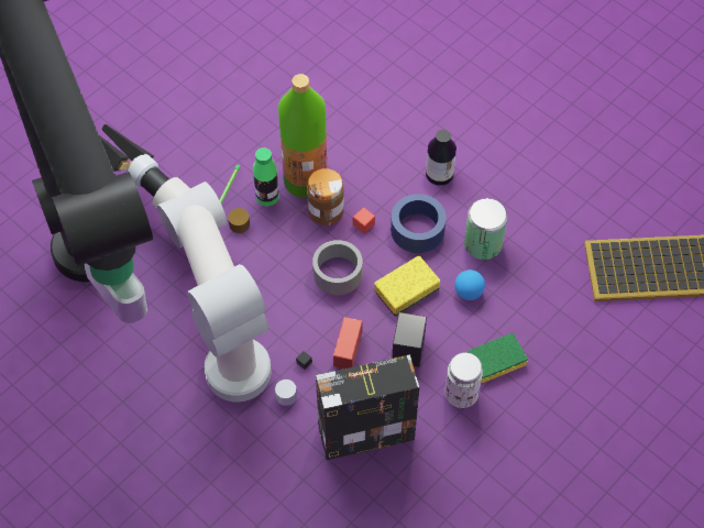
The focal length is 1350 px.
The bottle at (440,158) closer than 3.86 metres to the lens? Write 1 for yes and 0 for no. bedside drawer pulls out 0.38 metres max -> 1
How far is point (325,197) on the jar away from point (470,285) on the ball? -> 0.32 metres.
